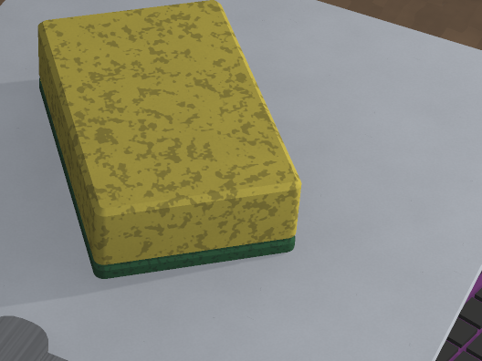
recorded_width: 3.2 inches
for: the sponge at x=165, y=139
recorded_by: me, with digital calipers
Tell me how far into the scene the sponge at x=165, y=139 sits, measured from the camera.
23.7 inches.
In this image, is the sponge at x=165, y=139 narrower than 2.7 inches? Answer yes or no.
No.
